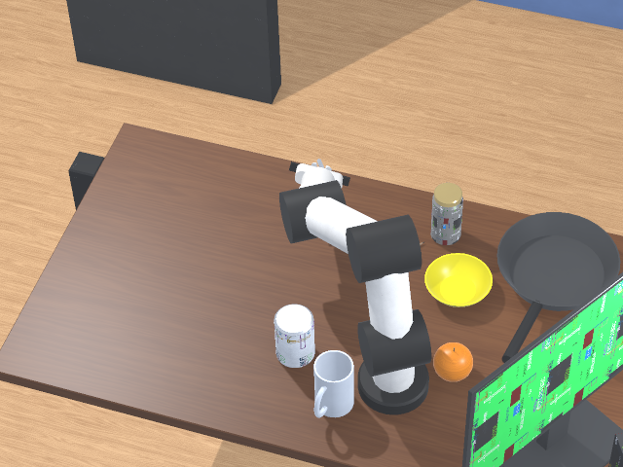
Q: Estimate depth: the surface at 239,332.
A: 3.33 m
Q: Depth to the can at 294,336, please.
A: 3.19 m
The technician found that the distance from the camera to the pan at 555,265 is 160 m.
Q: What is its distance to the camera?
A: That 160 m doesn't fit this picture. I'd estimate 3.41 m.
